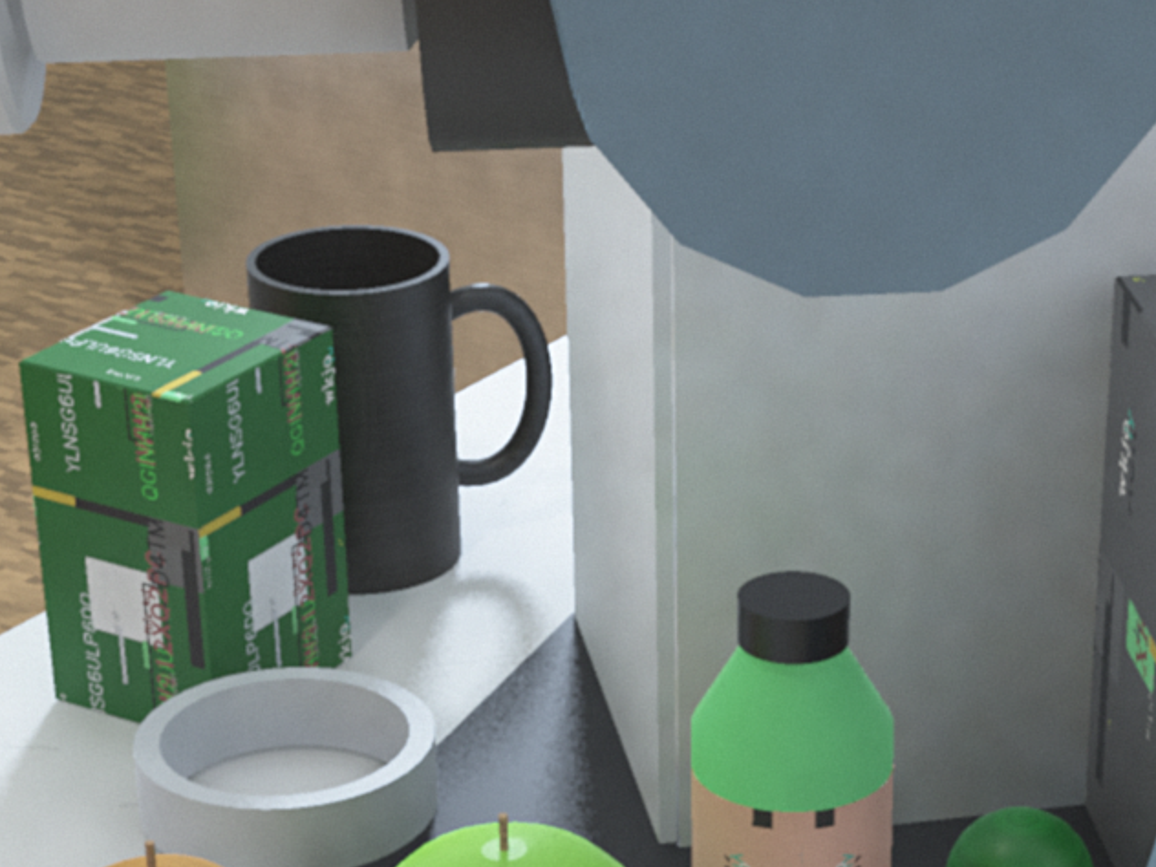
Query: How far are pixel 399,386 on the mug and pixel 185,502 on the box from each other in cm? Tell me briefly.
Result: Looks like 12.9 centimetres.
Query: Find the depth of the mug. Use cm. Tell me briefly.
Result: Estimated at 111.1 centimetres.
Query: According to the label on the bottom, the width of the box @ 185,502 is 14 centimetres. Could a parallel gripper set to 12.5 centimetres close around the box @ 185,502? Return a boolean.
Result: False
